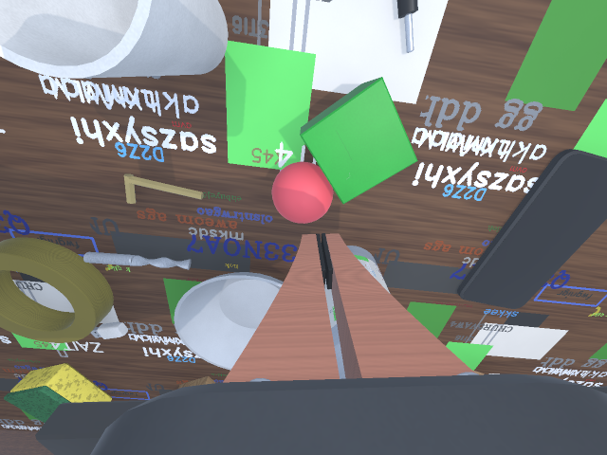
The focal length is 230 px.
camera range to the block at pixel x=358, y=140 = 12.3 centimetres
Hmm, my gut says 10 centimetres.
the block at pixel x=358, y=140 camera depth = 12.3 centimetres
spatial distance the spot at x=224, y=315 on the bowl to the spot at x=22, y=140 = 21.1 centimetres
